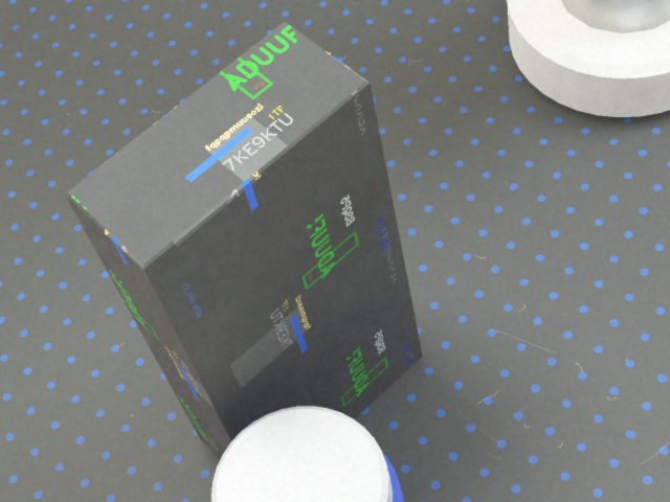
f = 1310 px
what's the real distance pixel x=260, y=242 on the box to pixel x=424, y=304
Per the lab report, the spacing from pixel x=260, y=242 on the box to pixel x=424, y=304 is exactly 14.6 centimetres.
14.6 centimetres.

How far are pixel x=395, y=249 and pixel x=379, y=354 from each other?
Approx. 5.2 centimetres.

